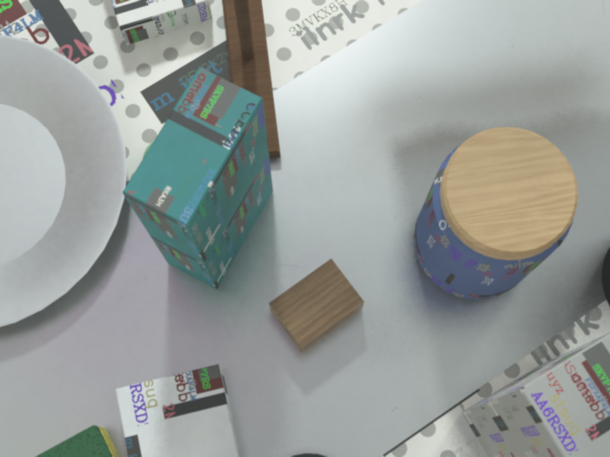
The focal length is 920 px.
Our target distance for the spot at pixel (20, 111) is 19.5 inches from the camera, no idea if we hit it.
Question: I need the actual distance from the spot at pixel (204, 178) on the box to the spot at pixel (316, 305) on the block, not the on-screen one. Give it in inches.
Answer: Approx. 6.3 inches.

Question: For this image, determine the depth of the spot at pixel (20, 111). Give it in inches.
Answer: Approx. 26.9 inches.

